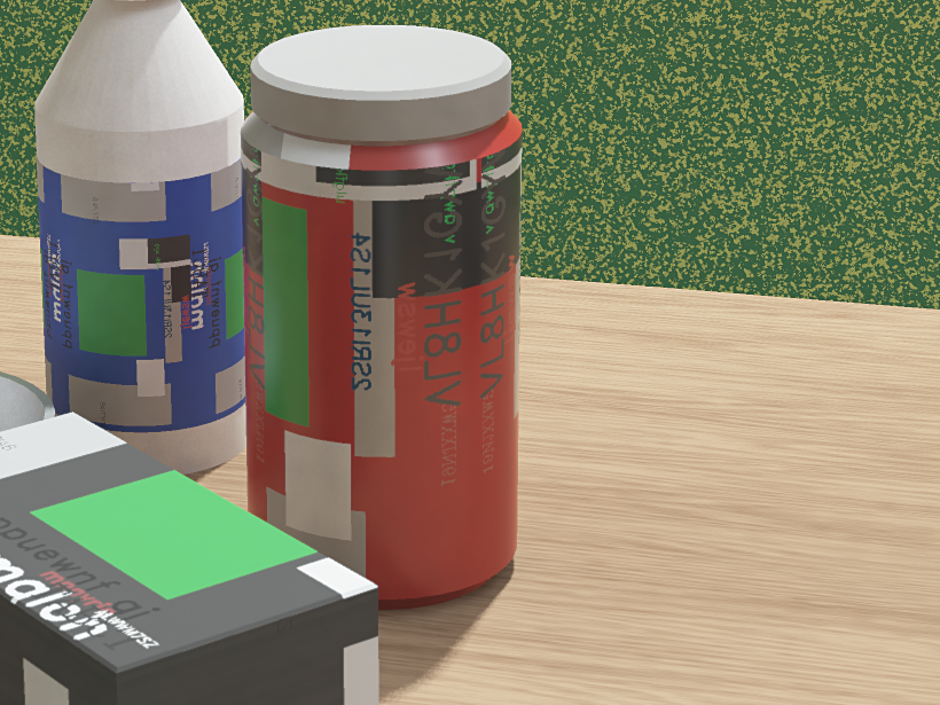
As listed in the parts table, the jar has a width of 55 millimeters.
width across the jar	55 millimeters
